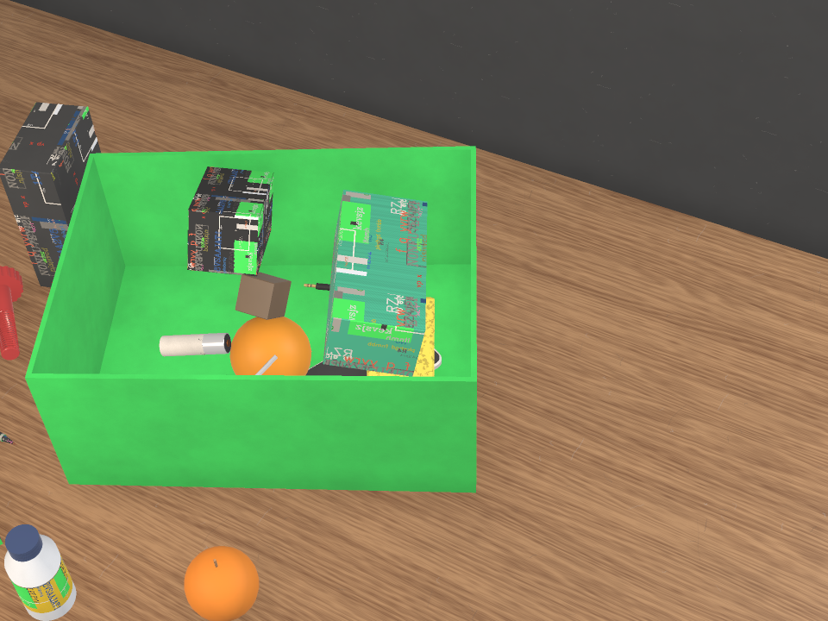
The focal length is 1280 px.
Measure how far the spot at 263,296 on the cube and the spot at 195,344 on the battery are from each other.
Close to 9 cm.
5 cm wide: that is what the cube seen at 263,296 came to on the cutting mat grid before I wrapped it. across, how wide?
5 cm wide.
